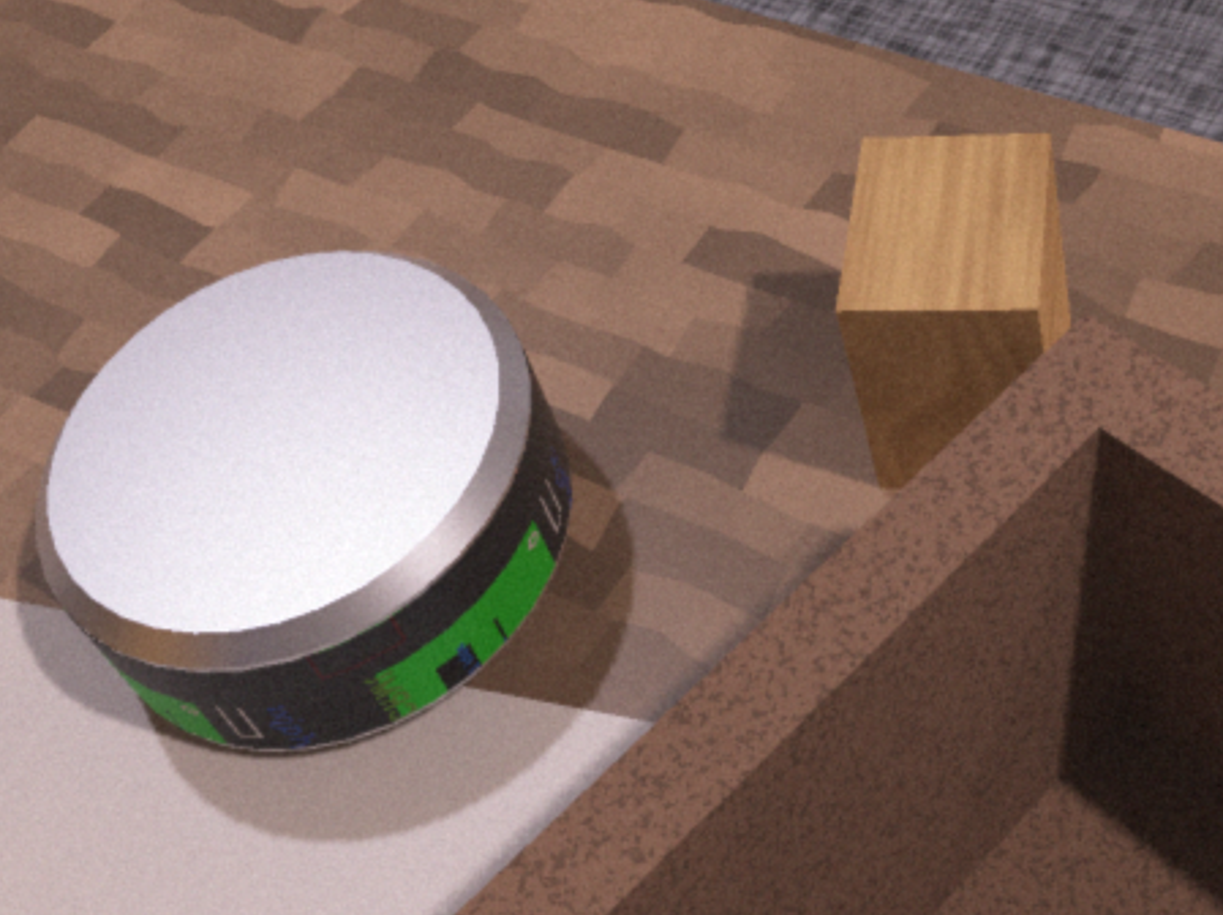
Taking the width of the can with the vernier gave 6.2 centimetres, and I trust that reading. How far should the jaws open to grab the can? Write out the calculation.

Real span ≈ 6.2 cm, as given
So the width is 6.2 cm.
